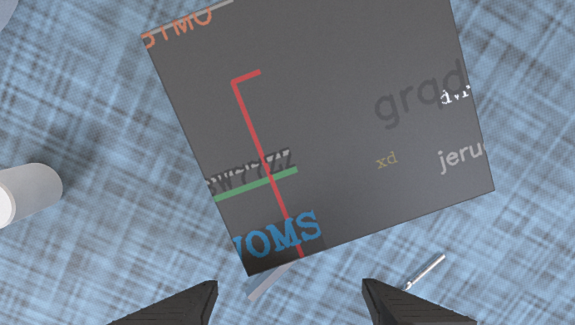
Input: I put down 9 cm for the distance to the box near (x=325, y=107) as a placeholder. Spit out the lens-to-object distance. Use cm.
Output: ~10 cm
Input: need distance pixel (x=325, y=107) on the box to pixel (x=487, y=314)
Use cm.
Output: ~18 cm
